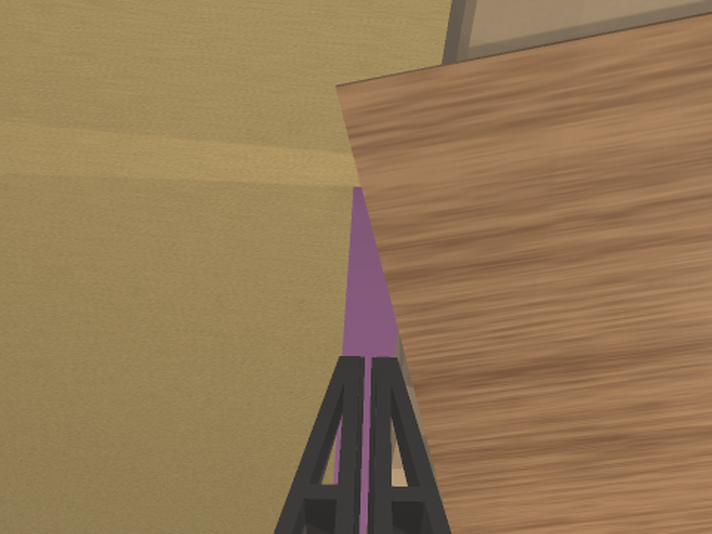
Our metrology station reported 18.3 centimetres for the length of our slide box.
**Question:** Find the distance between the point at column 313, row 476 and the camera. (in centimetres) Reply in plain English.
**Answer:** Roughly 10 centimetres from the viewpoint.

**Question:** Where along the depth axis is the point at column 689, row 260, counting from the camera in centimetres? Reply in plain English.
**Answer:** Around 18.7 centimetres.

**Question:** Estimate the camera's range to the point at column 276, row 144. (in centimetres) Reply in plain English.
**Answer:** About 106.6 centimetres from the camera.

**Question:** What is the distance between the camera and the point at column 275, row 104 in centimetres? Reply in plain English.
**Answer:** 102.6 centimetres or so.

